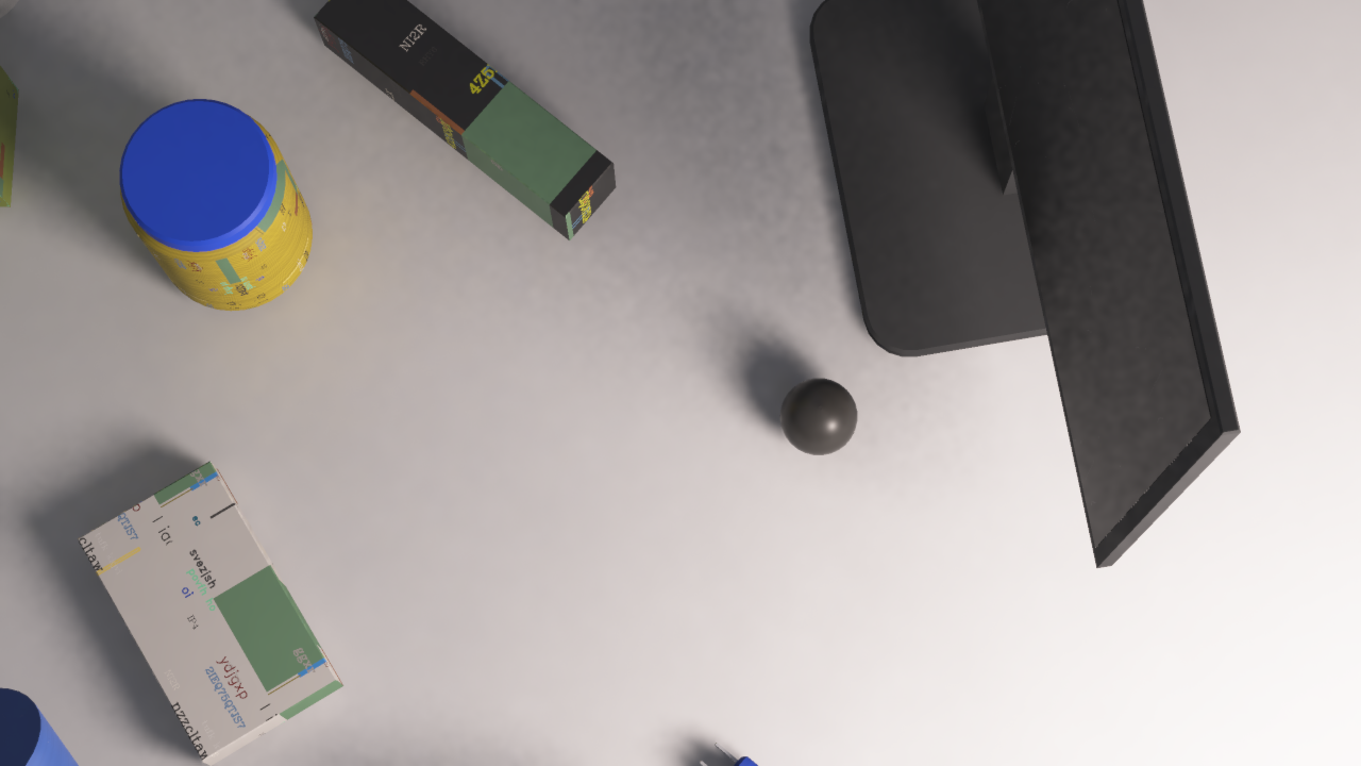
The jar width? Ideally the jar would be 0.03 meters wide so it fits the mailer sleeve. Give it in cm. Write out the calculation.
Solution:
Distance from the camera ≈ 135.8 cm
Edges: (148, 249), (283, 159)
Size in pixels = √((283 - 148)² + (249 - 159)²) = 162 px
Focal length ≈ 2580 px
Physical size = distance from the camera · size in pixels / focal length = 135.8 · 162 / 2580 = 8.5 cm
